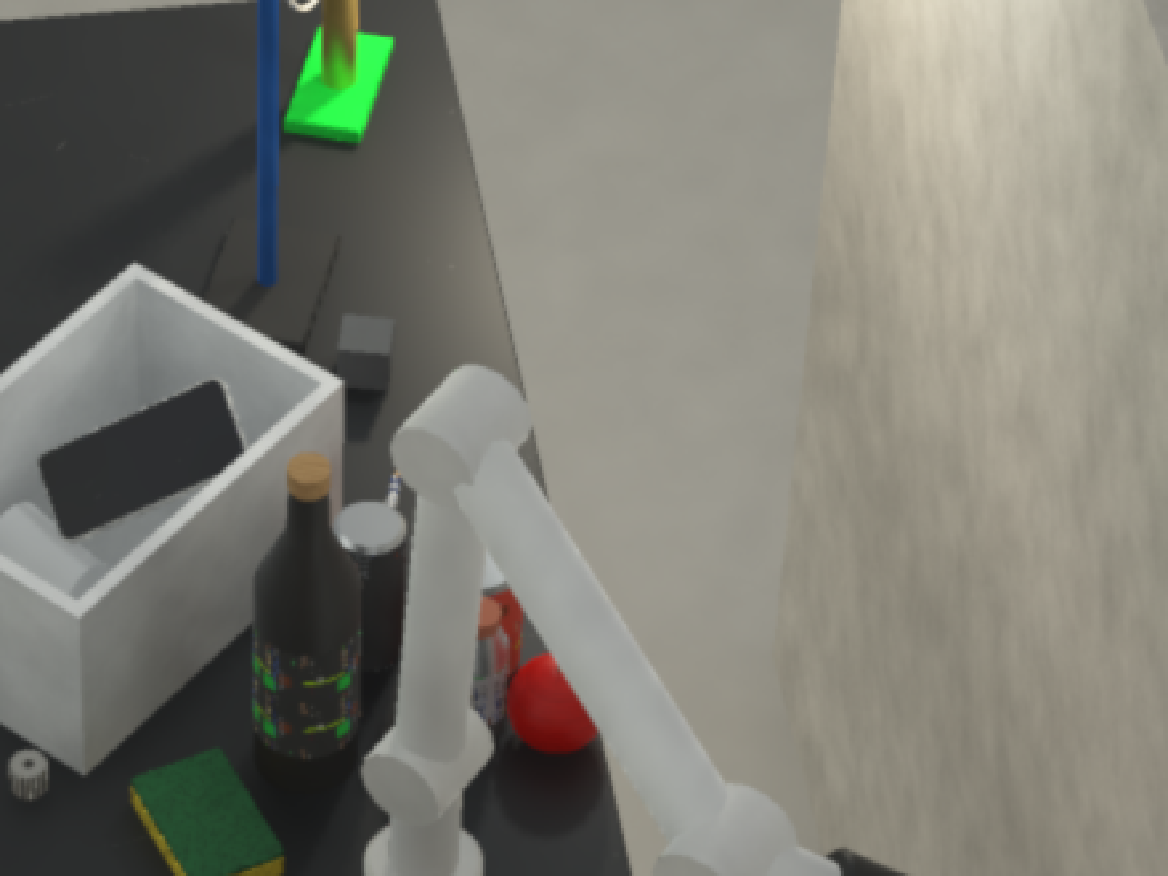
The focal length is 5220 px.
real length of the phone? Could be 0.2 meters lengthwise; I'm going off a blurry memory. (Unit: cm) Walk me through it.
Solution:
Distance from the camera ≈ 384.1 cm
Opposite edges: (48, 503), (237, 419)
Size in the image = √((237 − 48)² + (503 − 419)²) = 207 px
Actual size = distance from the camera × size in the image ÷ focal length = 384.1 × 207 ÷ 5220 = 15.2 cm
